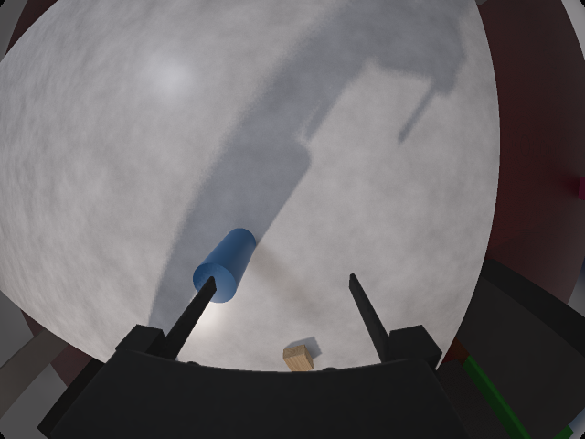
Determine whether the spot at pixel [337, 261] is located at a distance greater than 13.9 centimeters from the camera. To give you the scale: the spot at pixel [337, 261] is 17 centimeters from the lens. yep
